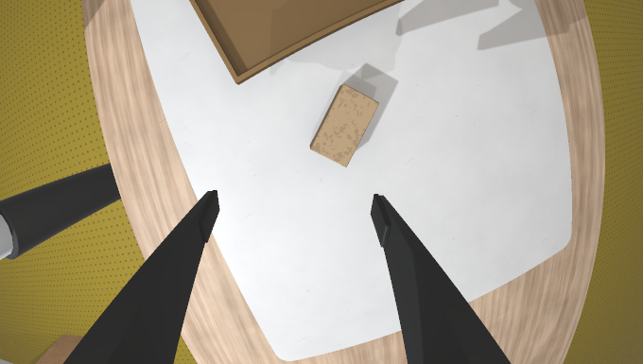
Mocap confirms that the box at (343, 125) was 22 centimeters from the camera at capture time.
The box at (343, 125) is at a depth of 22 centimeters.
